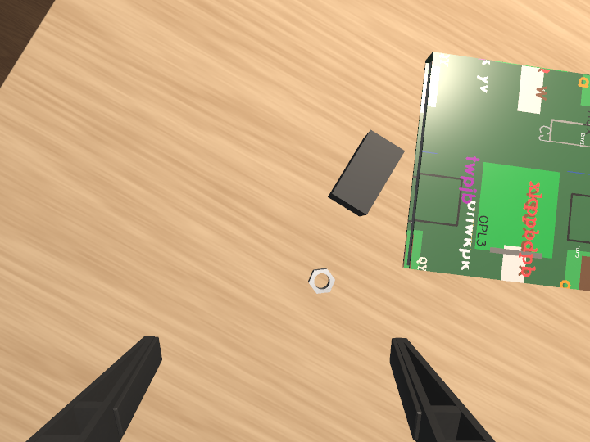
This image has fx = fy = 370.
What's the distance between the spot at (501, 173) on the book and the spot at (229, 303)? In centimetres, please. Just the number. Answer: 16.9
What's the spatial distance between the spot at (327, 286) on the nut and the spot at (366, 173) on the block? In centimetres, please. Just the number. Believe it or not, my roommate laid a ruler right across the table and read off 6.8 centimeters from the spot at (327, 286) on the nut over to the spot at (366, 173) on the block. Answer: 6.8
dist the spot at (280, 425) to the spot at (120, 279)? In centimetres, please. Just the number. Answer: 12.6
